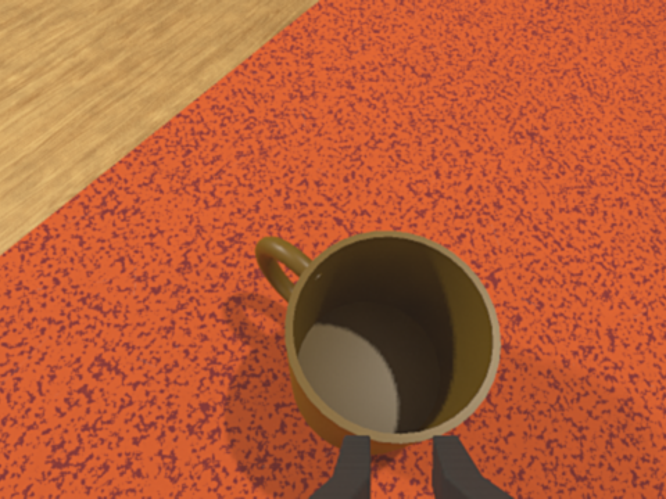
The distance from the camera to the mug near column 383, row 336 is 264 mm.
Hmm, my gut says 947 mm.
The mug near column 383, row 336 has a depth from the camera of 264 mm.
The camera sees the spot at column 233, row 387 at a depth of 251 mm.
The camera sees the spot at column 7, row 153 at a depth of 1134 mm.
